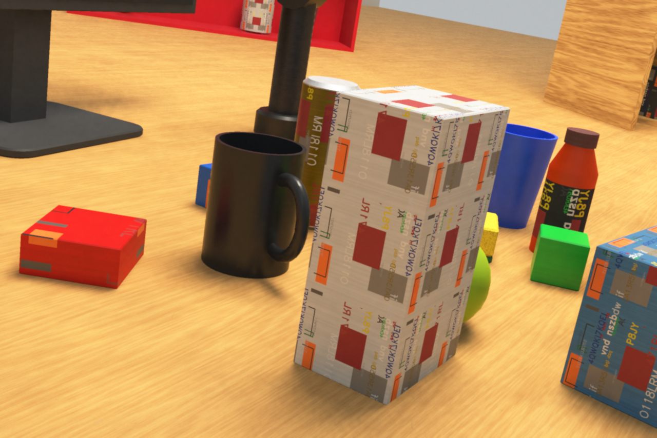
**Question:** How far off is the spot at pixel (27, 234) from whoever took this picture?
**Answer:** About 0.552 m.

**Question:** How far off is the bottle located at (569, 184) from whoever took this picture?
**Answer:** About 0.756 m.

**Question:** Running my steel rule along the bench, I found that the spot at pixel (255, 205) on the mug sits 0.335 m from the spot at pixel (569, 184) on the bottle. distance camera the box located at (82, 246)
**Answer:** About 0.583 m.

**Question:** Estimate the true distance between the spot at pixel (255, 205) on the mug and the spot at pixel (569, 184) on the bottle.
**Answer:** 0.335 m.

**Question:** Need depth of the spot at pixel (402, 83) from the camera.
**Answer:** About 1.962 m.

